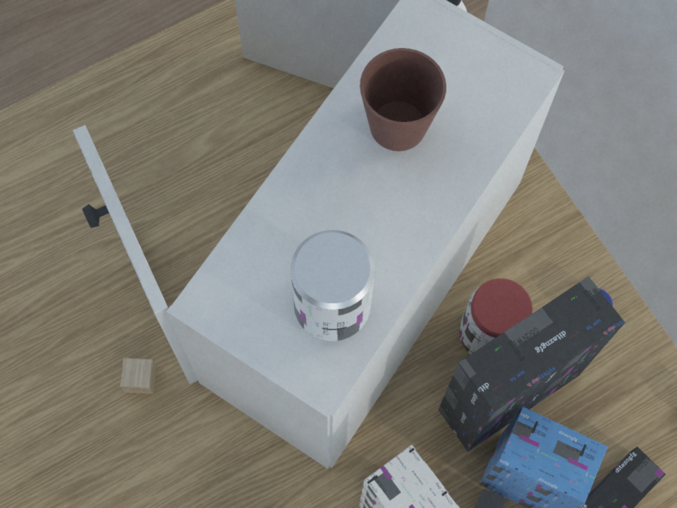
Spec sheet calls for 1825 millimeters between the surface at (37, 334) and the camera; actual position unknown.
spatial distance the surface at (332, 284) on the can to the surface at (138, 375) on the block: 434 millimeters
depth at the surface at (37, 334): 1370 millimeters
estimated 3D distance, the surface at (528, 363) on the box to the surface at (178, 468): 448 millimeters
